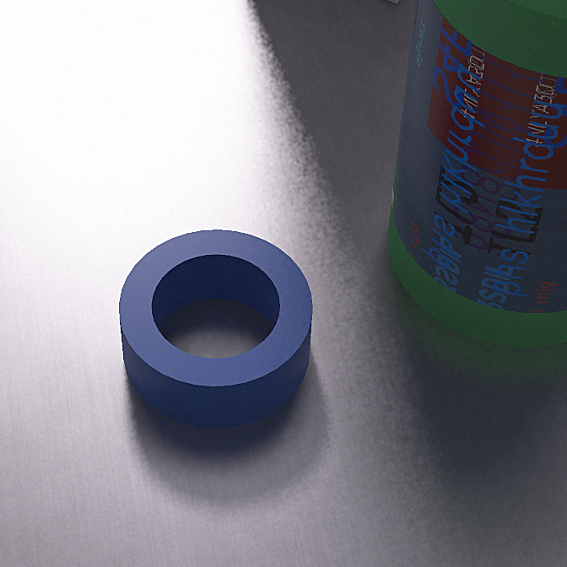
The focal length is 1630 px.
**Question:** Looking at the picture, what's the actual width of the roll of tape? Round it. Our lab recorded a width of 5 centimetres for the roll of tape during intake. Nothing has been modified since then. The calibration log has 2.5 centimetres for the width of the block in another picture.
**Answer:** 5 centimetres

